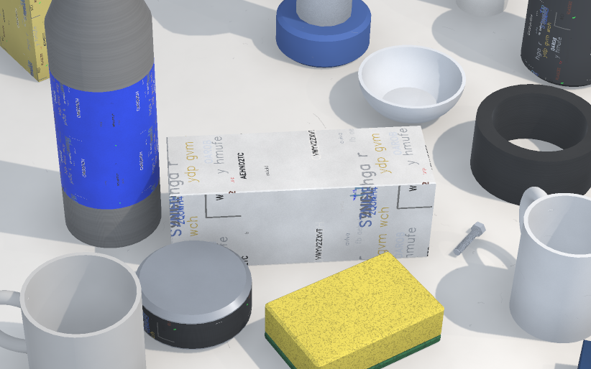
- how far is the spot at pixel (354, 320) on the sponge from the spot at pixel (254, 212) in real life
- About 4.6 inches.
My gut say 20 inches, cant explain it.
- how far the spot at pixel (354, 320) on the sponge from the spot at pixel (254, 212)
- About 4.6 inches.
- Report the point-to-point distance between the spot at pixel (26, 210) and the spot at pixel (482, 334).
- About 14.6 inches.
